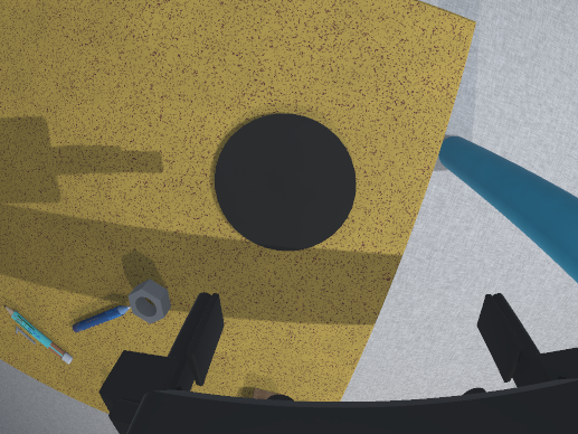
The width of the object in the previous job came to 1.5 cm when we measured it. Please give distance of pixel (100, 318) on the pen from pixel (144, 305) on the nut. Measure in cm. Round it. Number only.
6
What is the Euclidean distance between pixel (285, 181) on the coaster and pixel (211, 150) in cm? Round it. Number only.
6
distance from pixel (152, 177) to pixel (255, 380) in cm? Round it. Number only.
21
